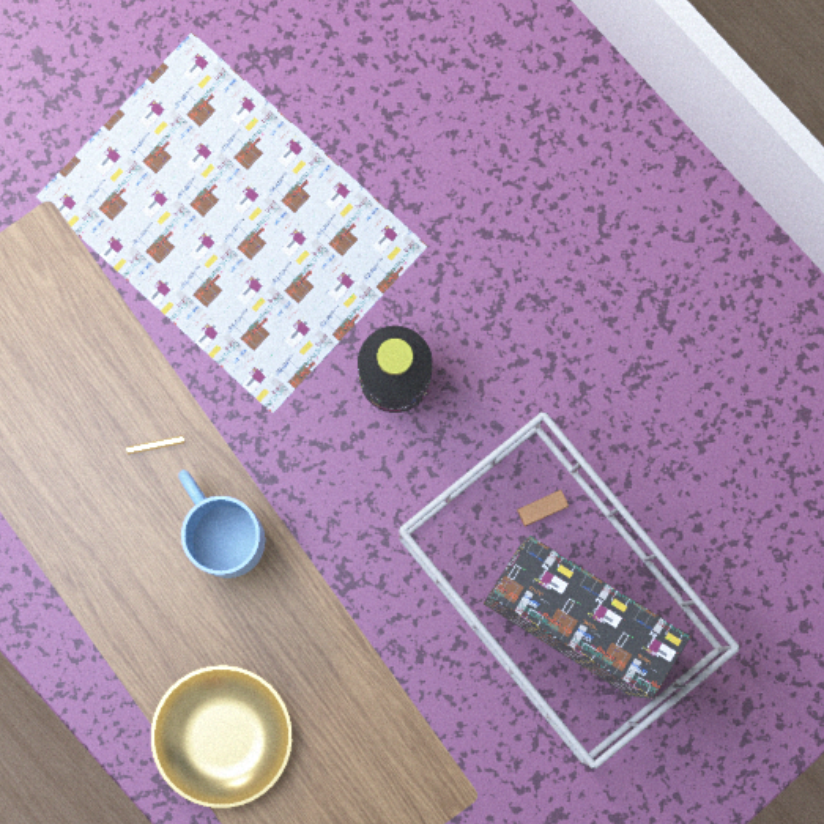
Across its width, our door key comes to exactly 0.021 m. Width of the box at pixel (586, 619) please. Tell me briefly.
0.07 m wide.
